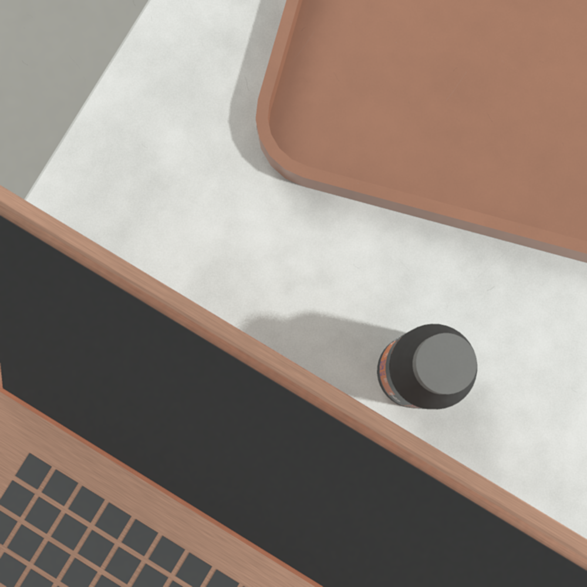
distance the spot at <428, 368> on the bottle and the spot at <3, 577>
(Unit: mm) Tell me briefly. They're about 290mm apart.
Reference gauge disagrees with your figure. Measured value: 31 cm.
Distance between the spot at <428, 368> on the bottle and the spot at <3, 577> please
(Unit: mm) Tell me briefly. It comes to 310mm.
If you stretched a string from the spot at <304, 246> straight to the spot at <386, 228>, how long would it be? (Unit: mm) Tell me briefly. 57mm
